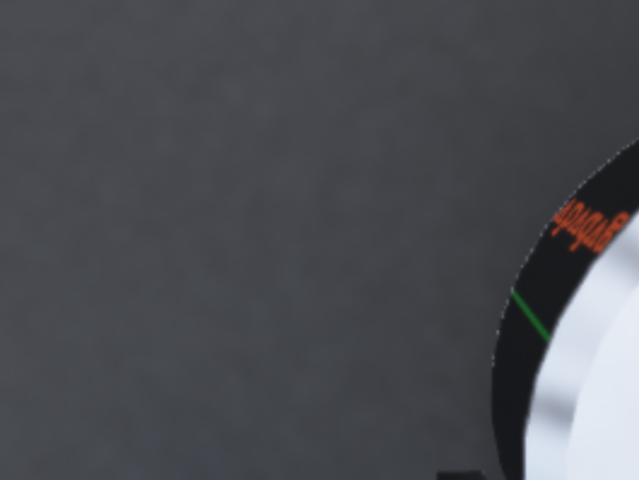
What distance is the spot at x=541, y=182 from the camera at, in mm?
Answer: 147 mm
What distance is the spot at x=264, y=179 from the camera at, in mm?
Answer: 147 mm
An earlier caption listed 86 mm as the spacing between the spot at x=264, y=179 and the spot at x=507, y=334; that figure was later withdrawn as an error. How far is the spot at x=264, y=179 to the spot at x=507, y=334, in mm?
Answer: 41 mm
